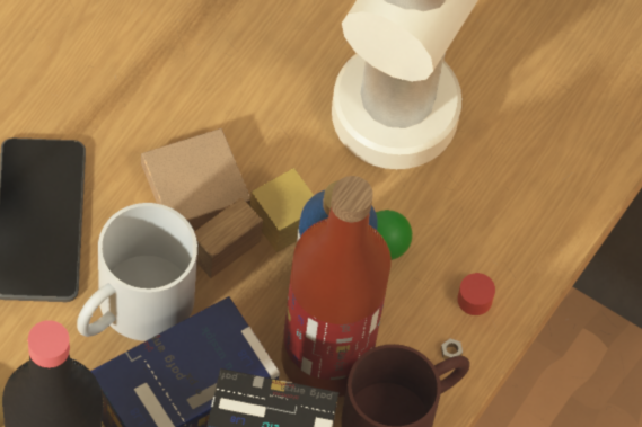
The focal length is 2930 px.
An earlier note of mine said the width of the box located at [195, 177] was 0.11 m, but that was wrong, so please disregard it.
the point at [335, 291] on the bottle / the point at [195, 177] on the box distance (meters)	0.28
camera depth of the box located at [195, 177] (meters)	2.48
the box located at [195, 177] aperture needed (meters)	0.07
